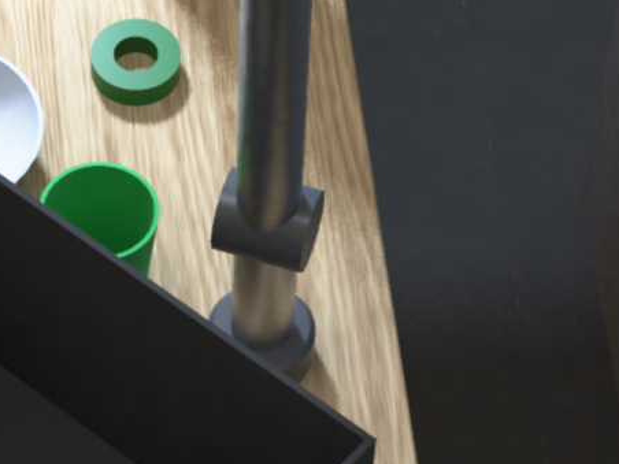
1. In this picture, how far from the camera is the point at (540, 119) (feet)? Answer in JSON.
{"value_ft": 11.7}
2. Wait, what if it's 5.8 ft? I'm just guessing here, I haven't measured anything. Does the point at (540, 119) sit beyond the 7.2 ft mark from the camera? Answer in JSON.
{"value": true}
